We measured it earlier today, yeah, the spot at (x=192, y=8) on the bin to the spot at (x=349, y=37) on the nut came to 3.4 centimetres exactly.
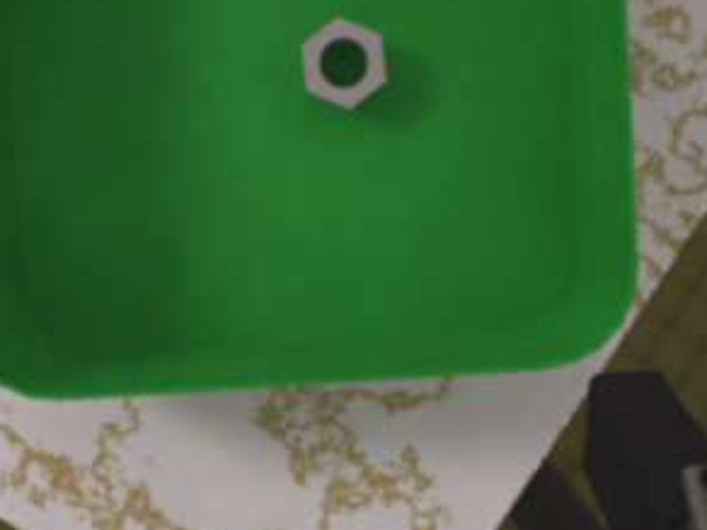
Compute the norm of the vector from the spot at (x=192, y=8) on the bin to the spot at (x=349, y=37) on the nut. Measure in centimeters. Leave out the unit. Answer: 3.4
